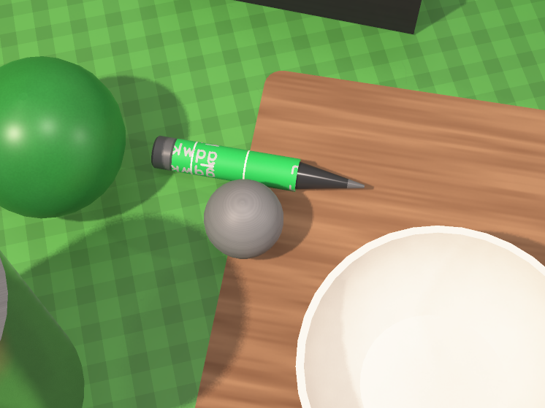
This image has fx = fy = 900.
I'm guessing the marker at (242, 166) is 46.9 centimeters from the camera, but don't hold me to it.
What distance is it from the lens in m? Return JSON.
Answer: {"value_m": 0.389}
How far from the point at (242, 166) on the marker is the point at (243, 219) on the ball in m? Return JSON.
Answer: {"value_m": 0.037}
